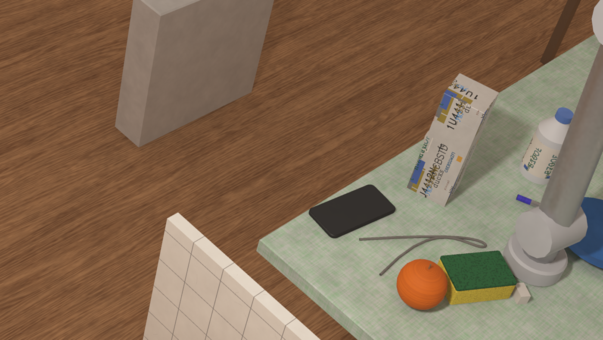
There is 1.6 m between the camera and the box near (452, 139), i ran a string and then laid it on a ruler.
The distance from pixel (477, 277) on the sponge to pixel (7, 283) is 1.2 m.
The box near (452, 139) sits 1.6 m from the camera.
